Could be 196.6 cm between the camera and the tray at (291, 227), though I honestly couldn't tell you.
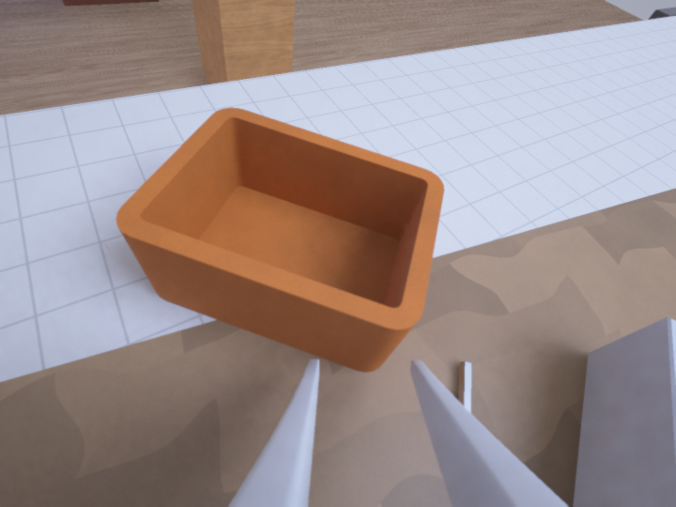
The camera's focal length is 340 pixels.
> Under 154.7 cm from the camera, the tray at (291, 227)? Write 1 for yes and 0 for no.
1
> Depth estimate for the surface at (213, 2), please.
The surface at (213, 2) sits about 120.9 cm away.
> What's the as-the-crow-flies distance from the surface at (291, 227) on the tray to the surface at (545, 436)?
Close to 14.5 cm.
